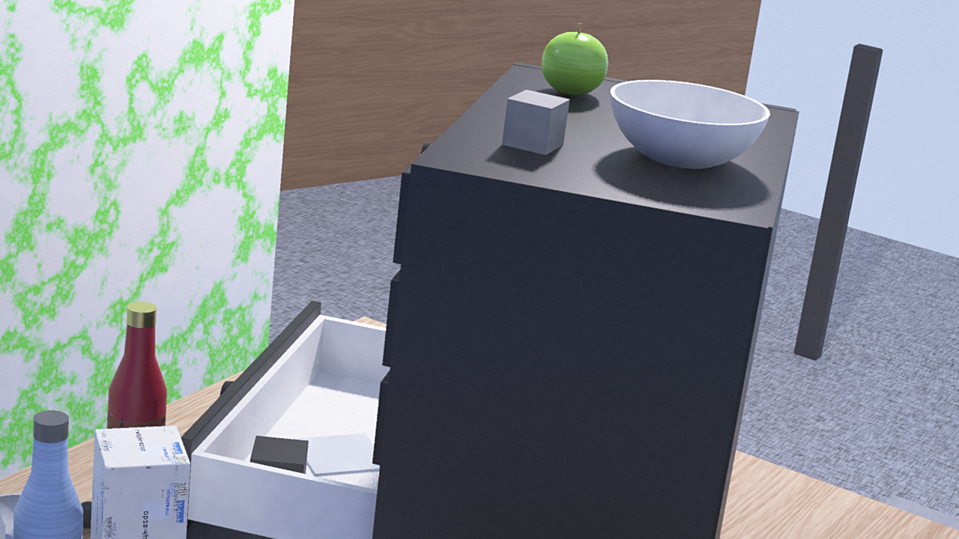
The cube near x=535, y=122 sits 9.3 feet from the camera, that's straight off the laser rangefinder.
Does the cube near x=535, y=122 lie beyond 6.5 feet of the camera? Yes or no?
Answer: yes
